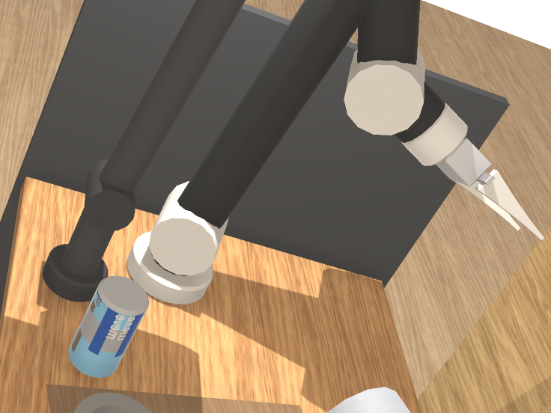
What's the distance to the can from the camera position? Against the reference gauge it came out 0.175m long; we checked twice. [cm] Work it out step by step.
Physical size ≈ 17.5 cm (your figure)
Opposite edges: (84, 373), (131, 280)
Size in pixels = √((131 - 84)² + (373 - 280)²) = 104 px
Focal length ≈ 1000 px
Depth = focal length · physical size / size in pixels = 1000 · 17.5 / 104 = 168.3 cm
